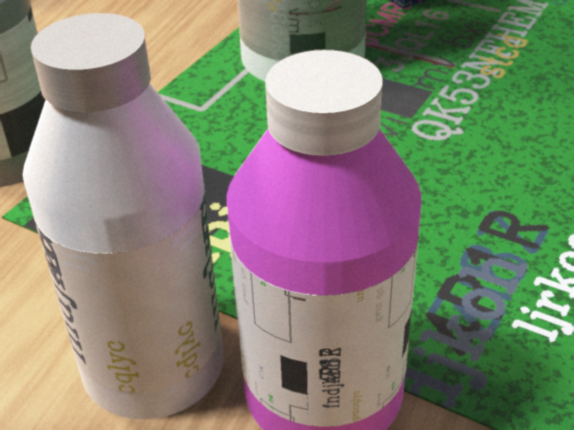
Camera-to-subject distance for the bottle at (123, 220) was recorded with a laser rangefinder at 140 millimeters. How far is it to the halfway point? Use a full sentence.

It works out to 70 millimeters.

